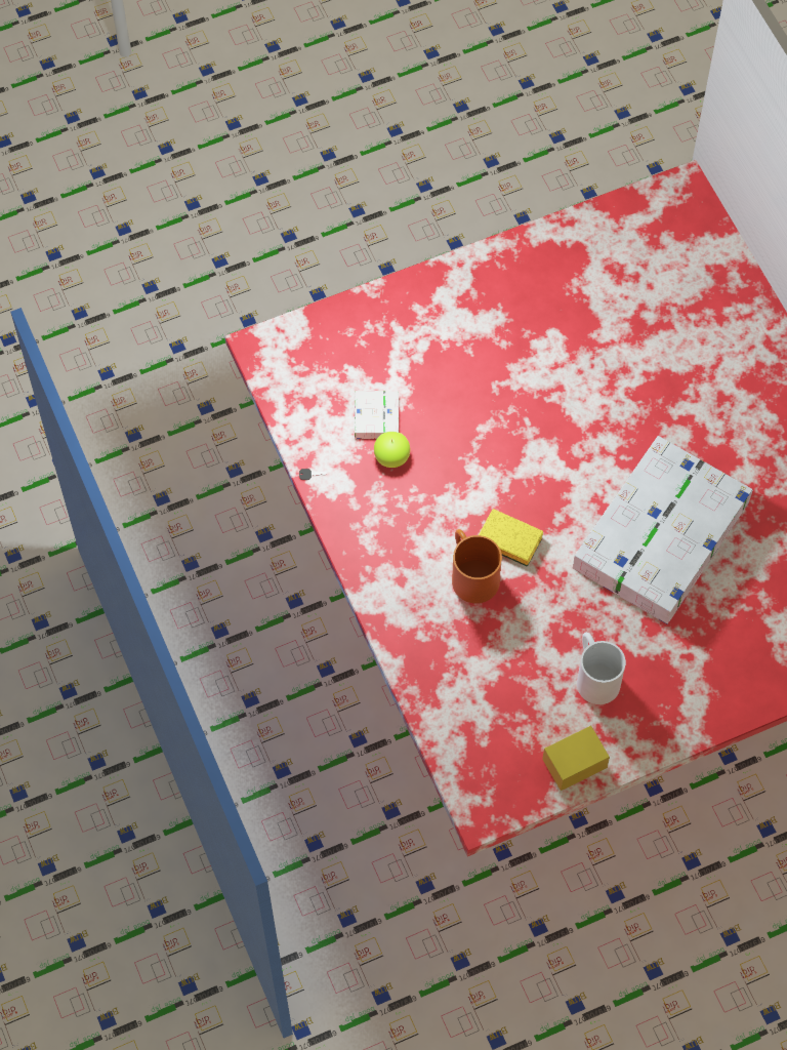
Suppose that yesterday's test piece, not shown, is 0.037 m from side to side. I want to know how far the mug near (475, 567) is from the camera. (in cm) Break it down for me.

Actual size ≈ 8.4 cm
Endpoints: (453, 565), (500, 569)
Size in the image = √((500 − 453)² + (569 − 565)²) = 47 px
Focal length ≈ 2340 px
Depth = focal length × actual size ÷ size in the image = 2340 × 8.4 ÷ 47 = 418.2 cm
